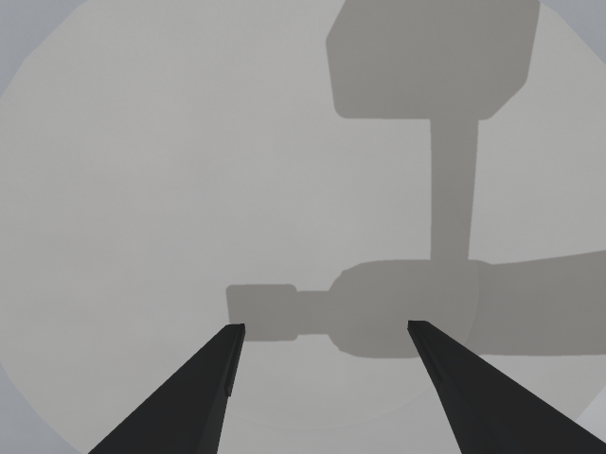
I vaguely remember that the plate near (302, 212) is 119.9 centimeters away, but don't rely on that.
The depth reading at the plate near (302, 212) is 12.5 centimeters.
